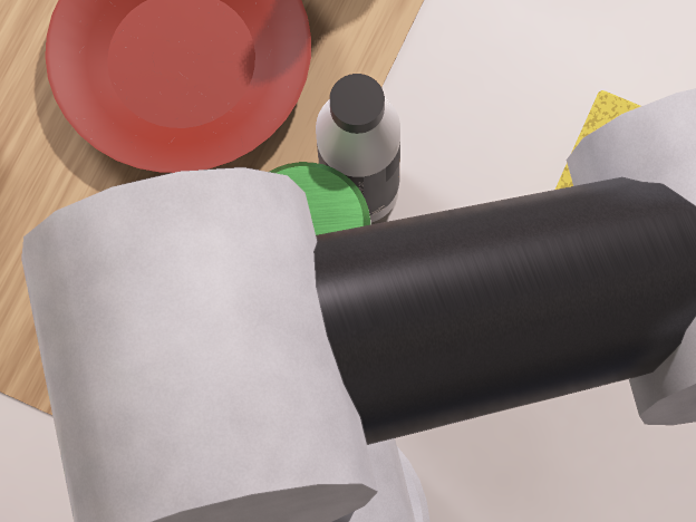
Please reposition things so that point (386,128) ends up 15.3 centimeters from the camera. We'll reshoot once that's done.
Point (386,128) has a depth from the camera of 106.9 centimeters.
